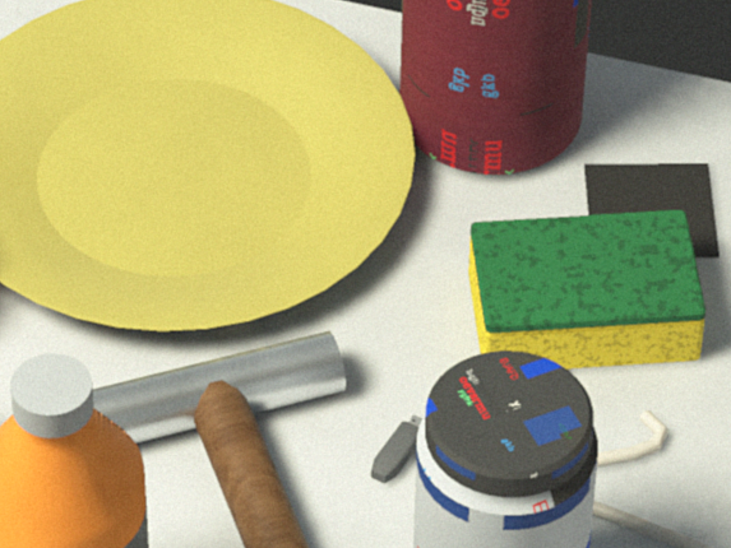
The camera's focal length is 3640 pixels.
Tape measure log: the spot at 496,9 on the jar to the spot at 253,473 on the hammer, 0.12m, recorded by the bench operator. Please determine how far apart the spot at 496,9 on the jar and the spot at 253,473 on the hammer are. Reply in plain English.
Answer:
Measured in 3D, the distance from the spot at 496,9 on the jar to the spot at 253,473 on the hammer is 0.12m.
